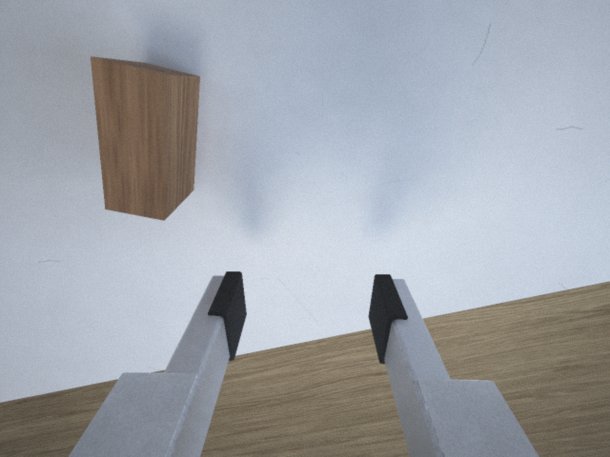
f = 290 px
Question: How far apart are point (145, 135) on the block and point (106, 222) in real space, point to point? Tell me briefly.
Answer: Roughly 87 mm.

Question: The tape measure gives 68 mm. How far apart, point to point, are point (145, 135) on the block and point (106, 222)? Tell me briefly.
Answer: 68 mm, going by the figure you gave.

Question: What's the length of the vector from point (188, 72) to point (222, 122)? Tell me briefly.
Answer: 20 mm

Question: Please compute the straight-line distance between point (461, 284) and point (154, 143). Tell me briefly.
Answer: 153 mm

